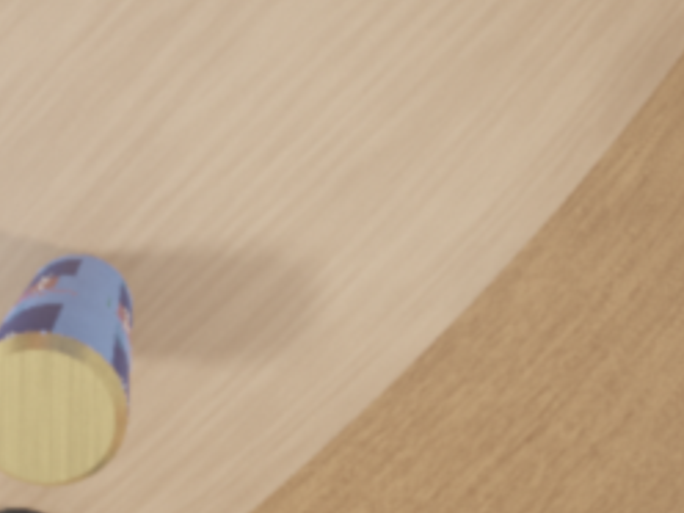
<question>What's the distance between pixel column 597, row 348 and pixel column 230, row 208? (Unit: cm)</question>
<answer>108 centimeters.</answer>
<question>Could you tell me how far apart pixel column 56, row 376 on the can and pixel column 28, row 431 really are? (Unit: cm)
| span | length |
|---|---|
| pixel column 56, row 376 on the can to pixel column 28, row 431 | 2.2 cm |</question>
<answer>2.2 centimeters.</answer>
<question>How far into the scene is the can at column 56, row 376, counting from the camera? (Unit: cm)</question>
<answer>18.1 centimeters.</answer>
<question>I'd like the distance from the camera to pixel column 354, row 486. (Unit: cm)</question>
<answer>117.2 centimeters.</answer>
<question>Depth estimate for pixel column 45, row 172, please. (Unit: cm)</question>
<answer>29.7 centimeters.</answer>
